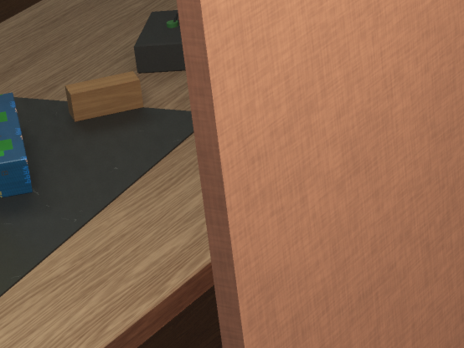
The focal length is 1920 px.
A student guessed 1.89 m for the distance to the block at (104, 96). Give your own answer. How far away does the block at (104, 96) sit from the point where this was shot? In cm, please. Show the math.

True span ≈ 8.4 cm
Endpoints: (68, 104), (140, 88)
Apparent span = √((140 - 68)² + (104 - 88)²) = 74 px
Distance from the camera = focal length × true span / apparent span = 1920 × 8.4 / 74 = 217.9 cm
